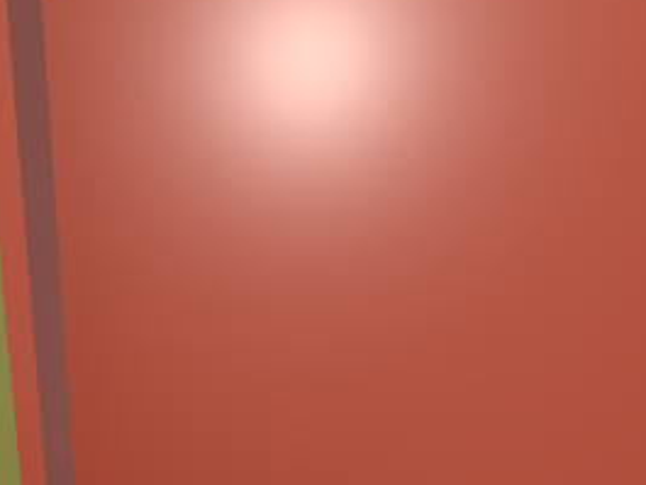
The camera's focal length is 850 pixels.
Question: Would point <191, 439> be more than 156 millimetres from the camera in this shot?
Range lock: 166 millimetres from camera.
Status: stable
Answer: Yes

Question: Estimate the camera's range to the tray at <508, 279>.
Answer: It's 162 millimetres away.

